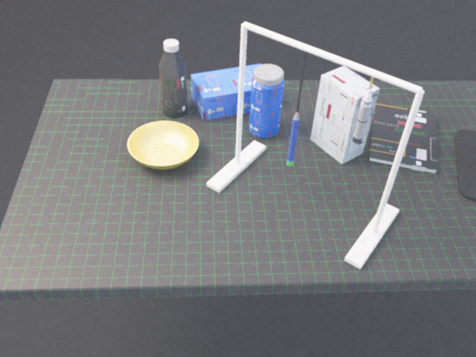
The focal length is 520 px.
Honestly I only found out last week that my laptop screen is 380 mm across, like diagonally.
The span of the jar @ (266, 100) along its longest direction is 153 mm.
